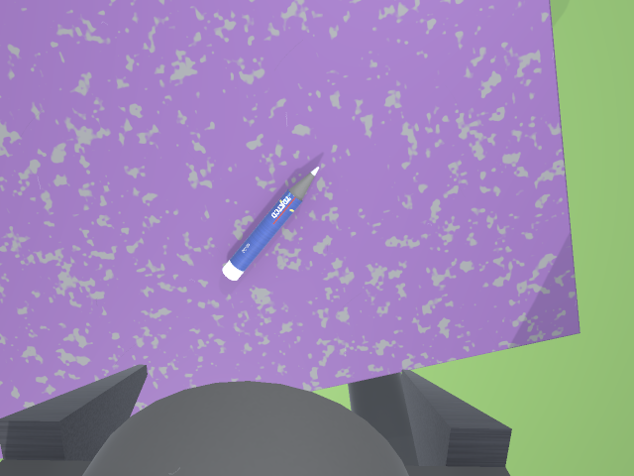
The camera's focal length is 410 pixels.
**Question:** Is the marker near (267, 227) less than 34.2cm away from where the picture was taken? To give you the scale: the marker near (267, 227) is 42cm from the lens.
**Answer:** No

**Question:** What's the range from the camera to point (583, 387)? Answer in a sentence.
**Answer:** Point (583, 387) sits 176.2cm from the camera.

